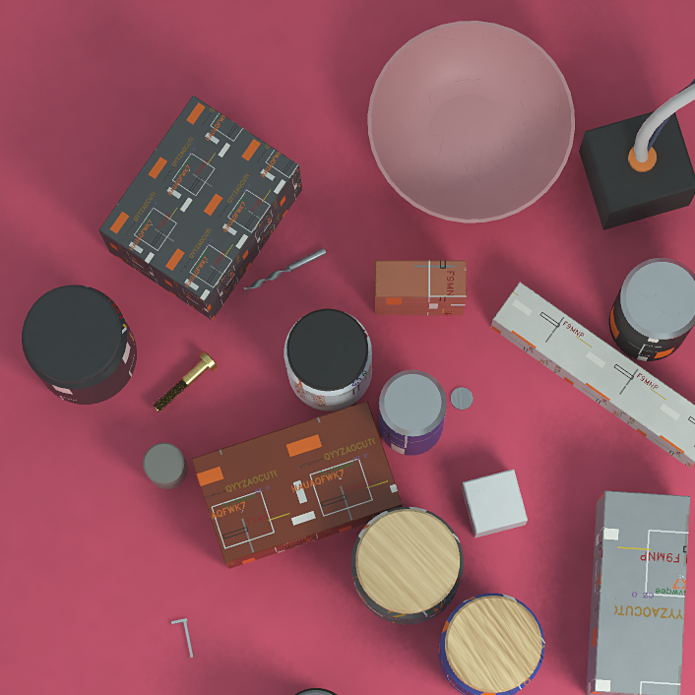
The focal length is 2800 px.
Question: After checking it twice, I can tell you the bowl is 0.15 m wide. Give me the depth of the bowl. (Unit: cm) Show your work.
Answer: Real span ~ 15.0 cm (from the question)
Opposite edges: (368, 122), (574, 122)
Span in the image = 574 - 368 = 206 px
Distance from the camera = focal length * real span / span in the image = 2800 * 15.0 / 206 = 203.9 cm
